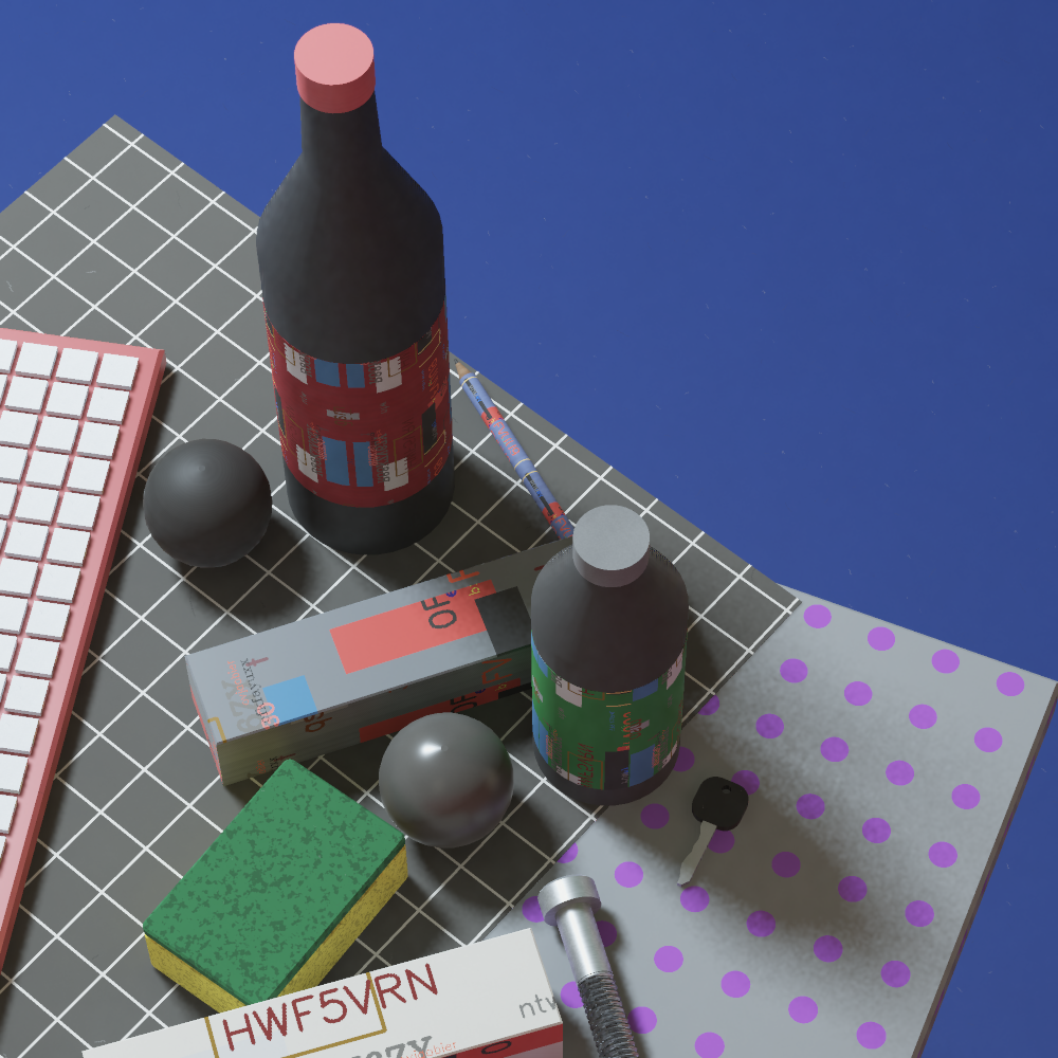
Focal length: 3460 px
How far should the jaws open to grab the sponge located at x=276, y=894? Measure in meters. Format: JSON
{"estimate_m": 0.07}

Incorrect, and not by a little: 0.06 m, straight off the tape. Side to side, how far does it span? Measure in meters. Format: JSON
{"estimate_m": 0.06}

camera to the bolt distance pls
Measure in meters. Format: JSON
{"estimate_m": 1.2}

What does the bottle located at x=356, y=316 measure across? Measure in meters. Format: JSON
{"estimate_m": 0.06}

